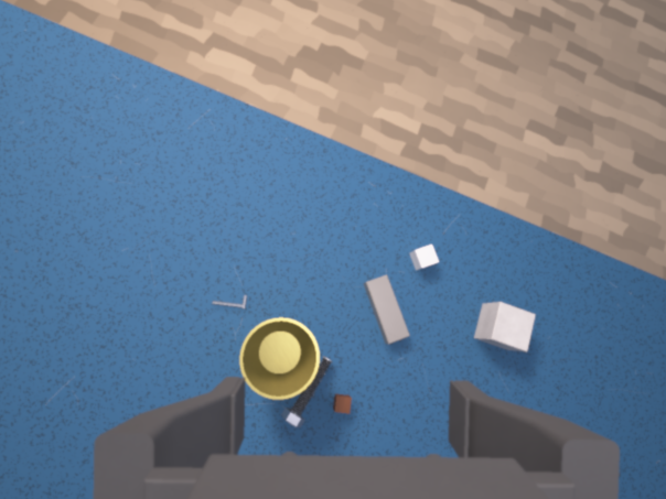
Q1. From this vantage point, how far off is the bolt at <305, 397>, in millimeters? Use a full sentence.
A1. Seen from the camera, the bolt at <305, 397> lies at a depth of 514 millimeters.

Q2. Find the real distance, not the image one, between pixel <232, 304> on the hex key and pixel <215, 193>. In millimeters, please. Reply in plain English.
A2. Straight-line distance, pixel <232, 304> on the hex key to pixel <215, 193>: 153 millimeters.

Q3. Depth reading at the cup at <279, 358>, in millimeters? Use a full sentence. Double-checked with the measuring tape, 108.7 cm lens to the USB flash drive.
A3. The distance from the camera to the cup at <279, 358> is 531 millimeters.

